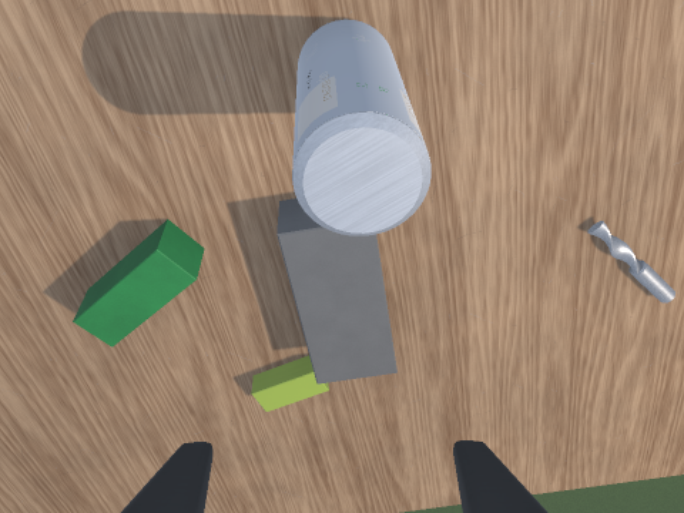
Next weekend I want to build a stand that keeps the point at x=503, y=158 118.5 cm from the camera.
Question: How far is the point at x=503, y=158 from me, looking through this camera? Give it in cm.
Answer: Approx. 37.5 centimeters

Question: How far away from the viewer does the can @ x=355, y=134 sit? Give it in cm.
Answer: Approx. 21.6 centimeters

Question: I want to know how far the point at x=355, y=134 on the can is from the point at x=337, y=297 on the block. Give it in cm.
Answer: Approx. 17.9 centimeters

